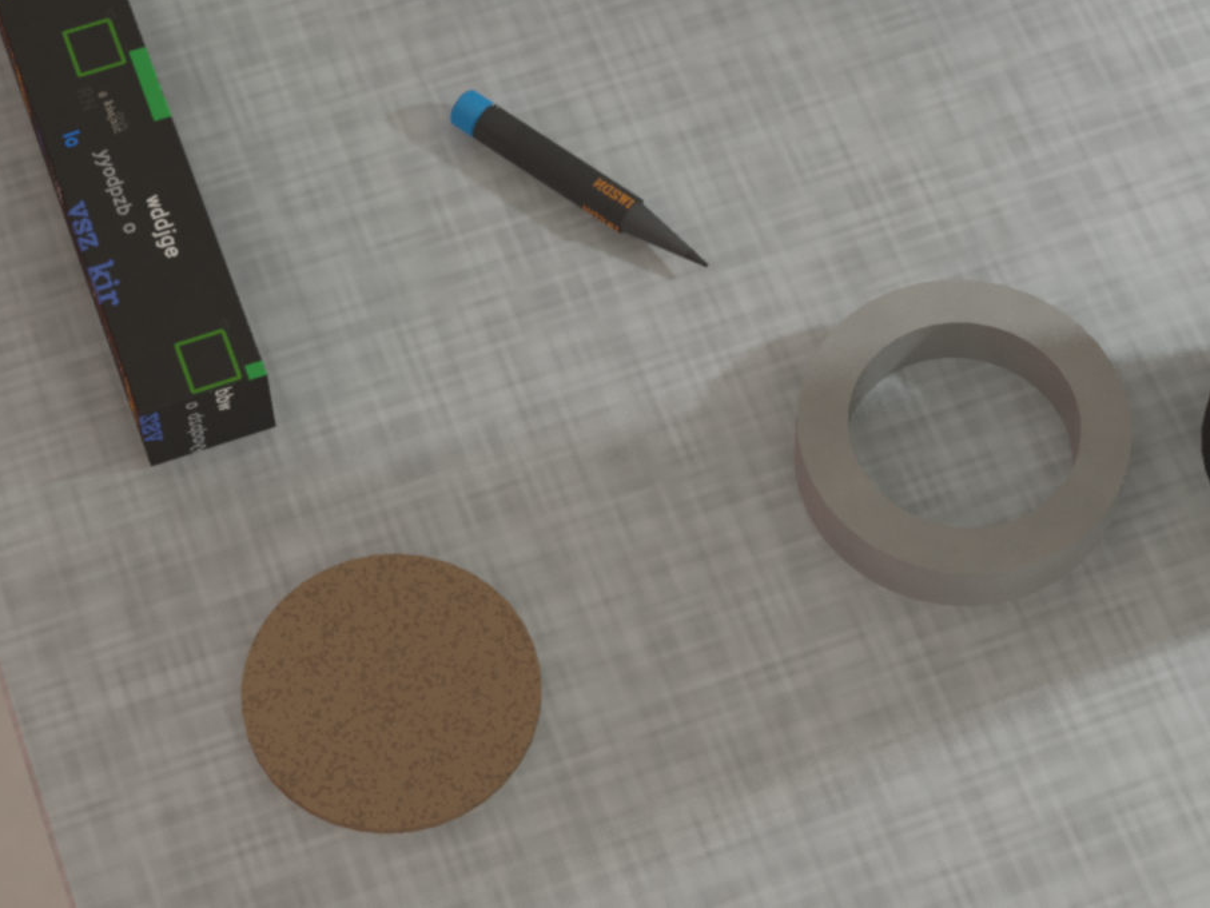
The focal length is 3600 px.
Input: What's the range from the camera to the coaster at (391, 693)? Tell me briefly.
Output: 45.1 inches from the camera.
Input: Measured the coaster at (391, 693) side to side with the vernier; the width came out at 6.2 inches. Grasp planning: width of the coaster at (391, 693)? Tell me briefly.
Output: 6.2 inches, as you mentioned.
